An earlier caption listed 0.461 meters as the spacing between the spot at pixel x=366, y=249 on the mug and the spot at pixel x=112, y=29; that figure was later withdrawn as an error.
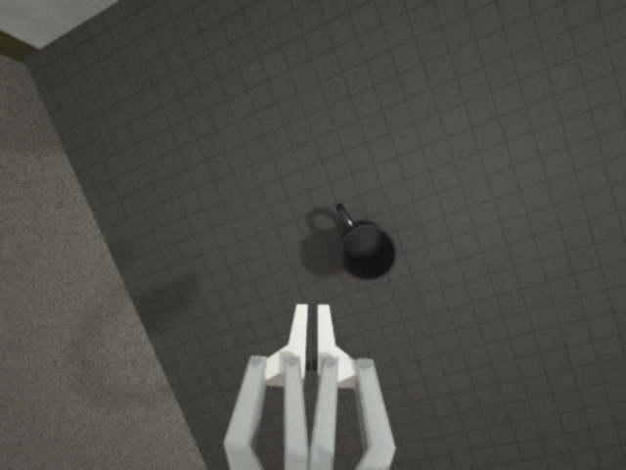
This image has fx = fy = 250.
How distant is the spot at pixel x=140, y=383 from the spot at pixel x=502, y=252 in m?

Somewhere around 1.916 meters.

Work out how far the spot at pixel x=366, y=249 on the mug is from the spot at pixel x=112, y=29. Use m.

0.521 meters or so.

